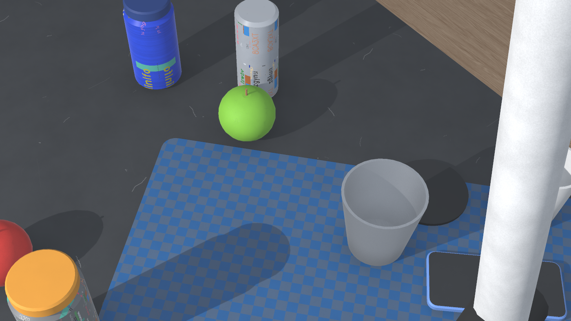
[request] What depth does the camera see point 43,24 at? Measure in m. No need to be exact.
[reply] I'd say 1.11 m.
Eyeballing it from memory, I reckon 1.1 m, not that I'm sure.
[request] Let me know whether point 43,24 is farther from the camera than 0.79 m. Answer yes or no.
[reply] yes
